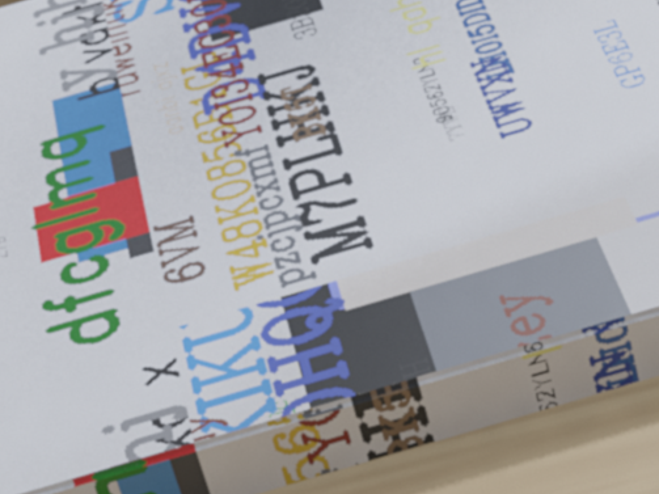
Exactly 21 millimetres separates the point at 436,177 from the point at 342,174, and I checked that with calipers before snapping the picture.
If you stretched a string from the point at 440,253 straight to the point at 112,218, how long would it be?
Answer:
It comes to 77 millimetres.
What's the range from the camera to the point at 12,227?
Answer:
The depth is 599 millimetres.
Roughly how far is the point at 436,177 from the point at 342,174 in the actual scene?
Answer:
The stated value is 21 millimetres.
